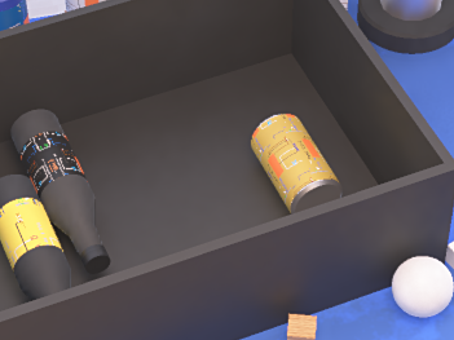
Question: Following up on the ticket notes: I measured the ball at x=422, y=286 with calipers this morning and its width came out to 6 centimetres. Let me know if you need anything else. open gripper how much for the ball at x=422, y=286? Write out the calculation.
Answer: True size ≈ 6.0 cm, as given
There's nothing to calculate: the width is 6.0 cm.
